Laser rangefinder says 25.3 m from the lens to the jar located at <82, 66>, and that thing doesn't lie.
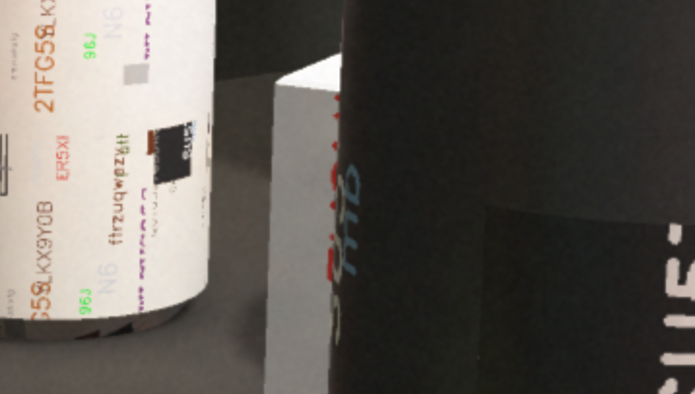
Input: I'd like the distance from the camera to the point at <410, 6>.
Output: 14.7 in
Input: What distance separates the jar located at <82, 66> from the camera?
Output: That 25.3 m doesn't fit this picture. I'd estimate 25.3 in.
